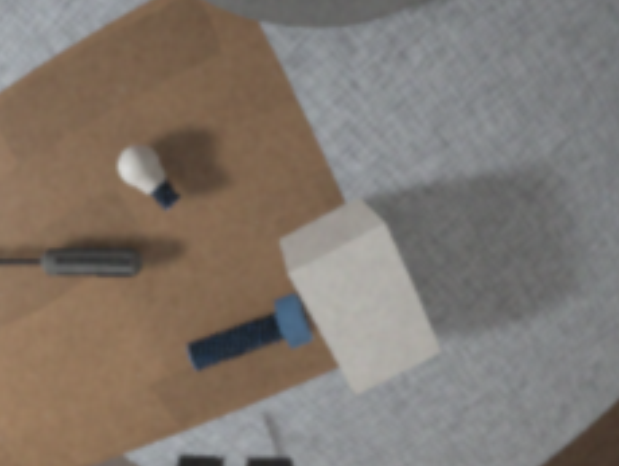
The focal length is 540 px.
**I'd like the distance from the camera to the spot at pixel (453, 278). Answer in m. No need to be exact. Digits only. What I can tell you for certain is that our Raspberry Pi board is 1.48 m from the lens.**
0.34

